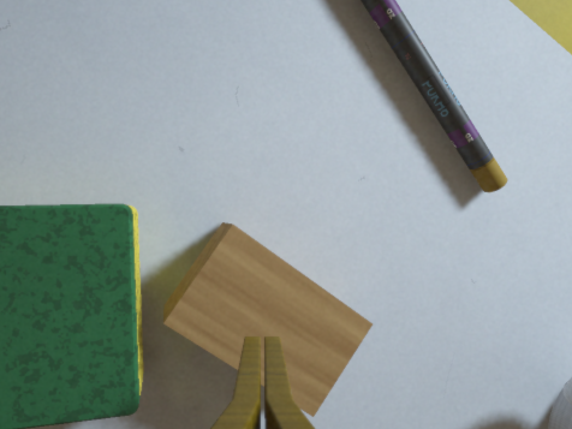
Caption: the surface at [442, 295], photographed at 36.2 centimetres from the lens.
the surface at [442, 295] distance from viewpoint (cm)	36.2
